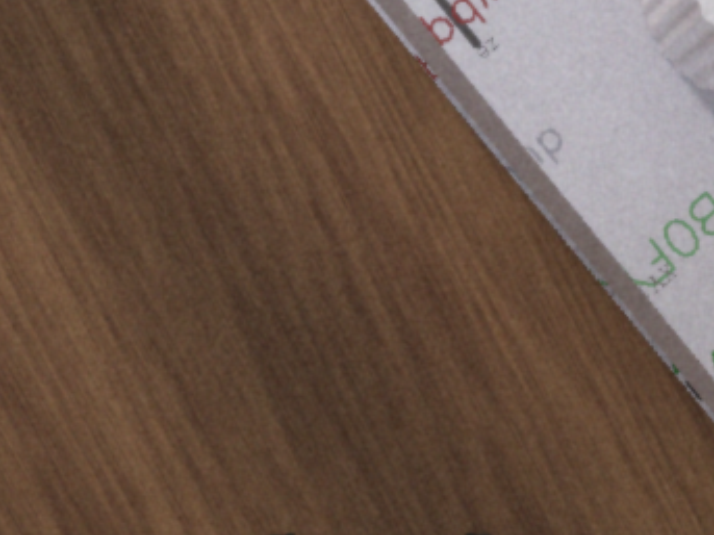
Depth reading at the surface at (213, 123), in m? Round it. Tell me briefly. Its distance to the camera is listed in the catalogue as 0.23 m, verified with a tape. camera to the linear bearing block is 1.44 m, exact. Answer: The depth is 0.23 m.
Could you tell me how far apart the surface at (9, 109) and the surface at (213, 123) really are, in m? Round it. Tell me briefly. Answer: Straight line: 0.06 m.
